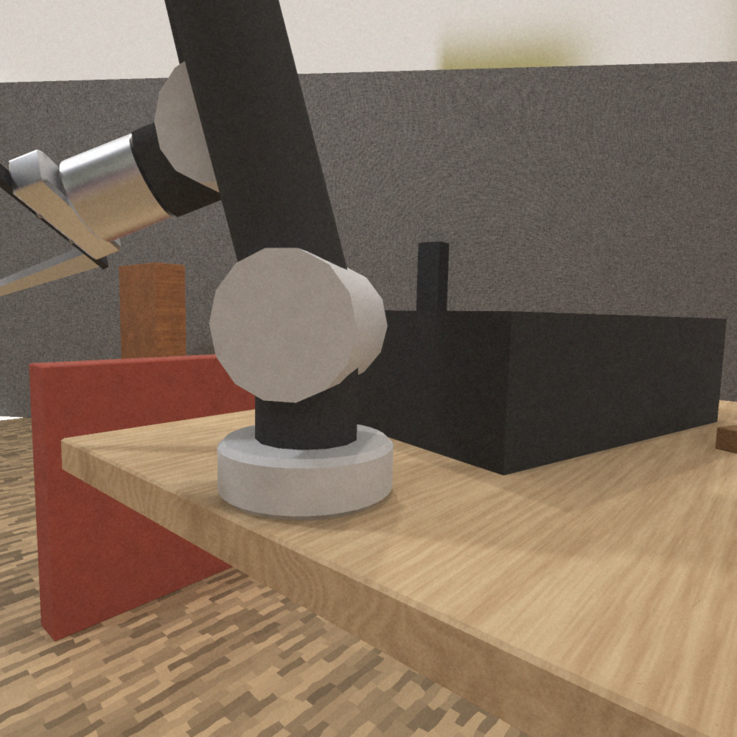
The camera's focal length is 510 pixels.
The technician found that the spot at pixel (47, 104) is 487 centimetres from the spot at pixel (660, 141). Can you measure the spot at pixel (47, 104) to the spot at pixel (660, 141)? From the spot at pixel (47, 104) to the spot at pixel (660, 141) it is 487 centimetres.
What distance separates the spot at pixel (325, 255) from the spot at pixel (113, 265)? The segment joining the spot at pixel (325, 255) and the spot at pixel (113, 265) has a length of 457.1 centimetres.
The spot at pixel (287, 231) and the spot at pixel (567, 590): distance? The distance from the spot at pixel (287, 231) to the spot at pixel (567, 590) is 26 centimetres.
